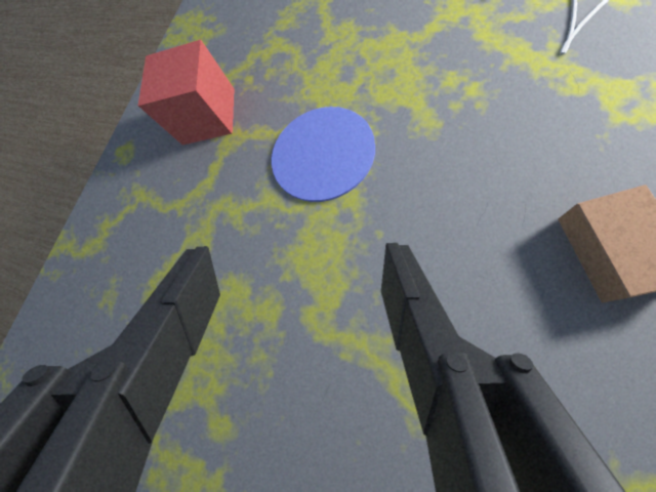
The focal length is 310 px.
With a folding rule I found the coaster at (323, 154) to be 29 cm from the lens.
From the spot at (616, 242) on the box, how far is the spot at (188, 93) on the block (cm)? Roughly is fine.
34 cm
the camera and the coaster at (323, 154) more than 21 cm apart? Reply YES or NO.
YES
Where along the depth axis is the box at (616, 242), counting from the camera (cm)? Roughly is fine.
That's 19 cm.
